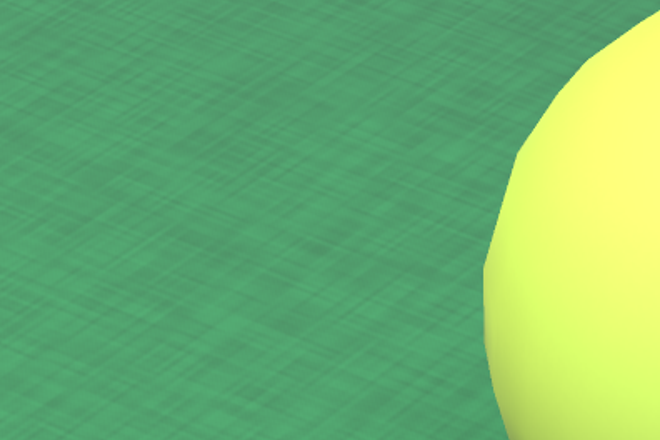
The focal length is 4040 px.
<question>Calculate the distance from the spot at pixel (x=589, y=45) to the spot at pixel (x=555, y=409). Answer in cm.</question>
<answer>15.5 cm.</answer>
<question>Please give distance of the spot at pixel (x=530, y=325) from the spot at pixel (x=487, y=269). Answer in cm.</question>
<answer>1.7 cm.</answer>
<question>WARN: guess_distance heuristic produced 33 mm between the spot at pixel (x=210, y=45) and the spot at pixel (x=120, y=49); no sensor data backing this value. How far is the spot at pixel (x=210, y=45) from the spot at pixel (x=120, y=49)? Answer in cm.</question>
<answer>1.3 cm.</answer>
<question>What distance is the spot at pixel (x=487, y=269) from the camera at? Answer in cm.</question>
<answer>44.7 cm.</answer>
